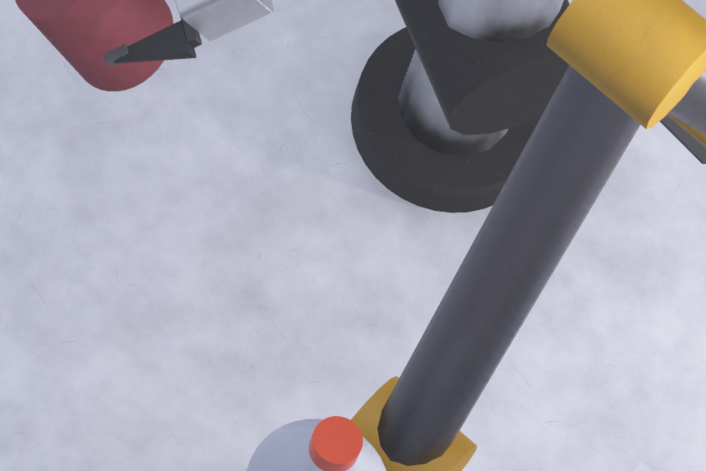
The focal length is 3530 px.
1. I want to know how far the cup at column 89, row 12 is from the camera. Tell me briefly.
2.08 m, roughly.
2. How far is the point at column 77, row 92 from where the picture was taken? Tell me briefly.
Depth: 2.48 m.
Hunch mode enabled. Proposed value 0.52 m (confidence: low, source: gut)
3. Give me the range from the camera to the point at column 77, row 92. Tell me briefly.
Maybe 2.48 m.
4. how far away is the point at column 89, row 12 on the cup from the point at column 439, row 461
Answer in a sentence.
That's roughly 0.36 m.
